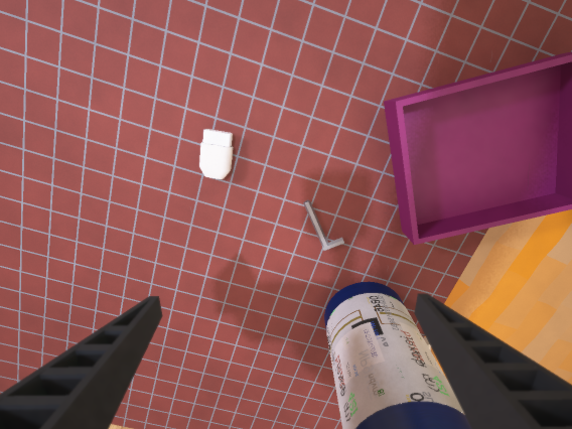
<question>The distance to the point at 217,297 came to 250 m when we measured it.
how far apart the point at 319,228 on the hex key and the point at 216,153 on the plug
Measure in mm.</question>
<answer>I get 88 millimeters.</answer>
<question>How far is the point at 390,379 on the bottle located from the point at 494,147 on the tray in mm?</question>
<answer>The distance is about 160 millimeters.</answer>
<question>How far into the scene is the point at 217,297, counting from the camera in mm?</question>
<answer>250 m can't be right. It looks like about 246 millimeters.</answer>
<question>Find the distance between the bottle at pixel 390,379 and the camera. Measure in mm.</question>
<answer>Approximately 158 millimeters.</answer>
